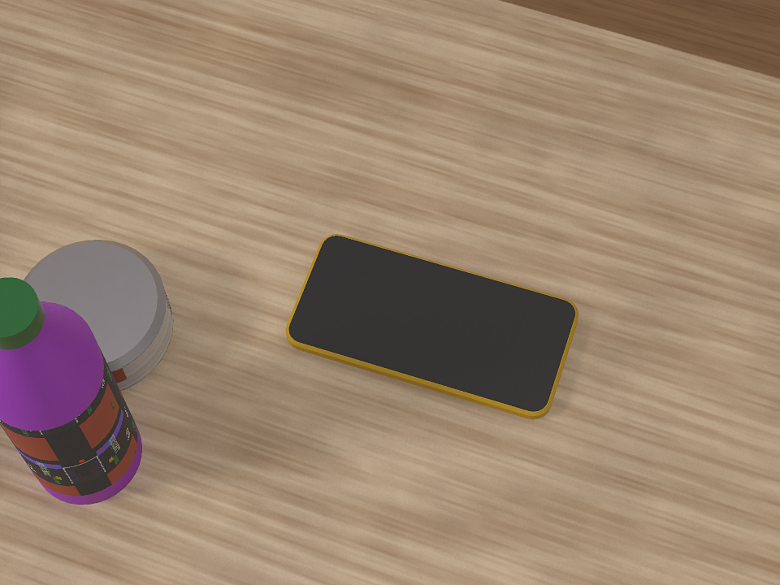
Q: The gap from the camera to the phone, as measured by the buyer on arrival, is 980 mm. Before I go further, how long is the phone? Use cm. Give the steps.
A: Distance from the camera = 98.0 cm (from the question)
Opposite edges: (303, 285), (564, 364)
Size in the image = sqrt((564 - 303)^2 + (364 - 285)^2) = 273 px
Focal length: about 1560 px
Real size = distance from the camera * size in the image / focal length = 98.0 * 273 / 1560 = 17.1 cm
